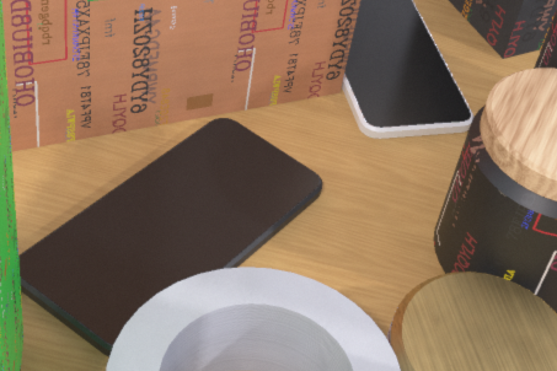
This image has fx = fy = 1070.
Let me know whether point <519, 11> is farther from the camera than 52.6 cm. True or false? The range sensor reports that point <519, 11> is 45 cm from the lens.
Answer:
false
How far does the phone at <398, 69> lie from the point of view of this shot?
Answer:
44.5 cm
